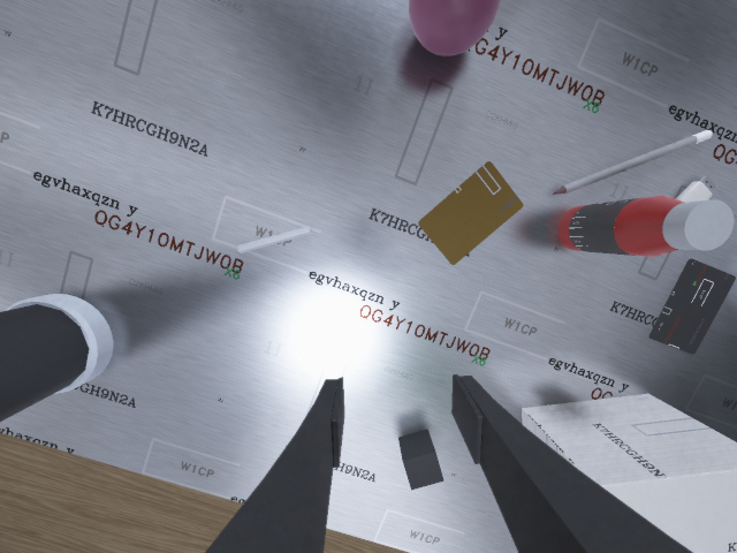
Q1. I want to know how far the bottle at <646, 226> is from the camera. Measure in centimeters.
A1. 19.6

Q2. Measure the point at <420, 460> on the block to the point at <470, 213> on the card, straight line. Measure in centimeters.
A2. 23.4

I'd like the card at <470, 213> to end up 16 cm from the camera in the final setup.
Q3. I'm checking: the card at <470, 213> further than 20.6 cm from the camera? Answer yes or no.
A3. yes

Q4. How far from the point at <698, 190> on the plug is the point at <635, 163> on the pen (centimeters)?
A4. 6.6

